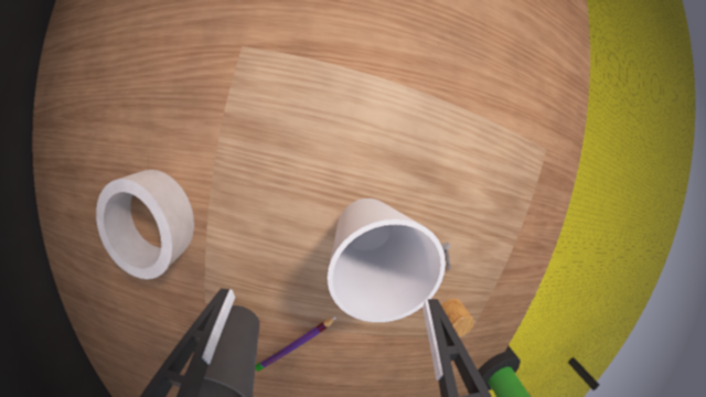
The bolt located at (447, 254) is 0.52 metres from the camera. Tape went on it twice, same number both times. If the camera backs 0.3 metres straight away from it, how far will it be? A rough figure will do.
0.82 metres.
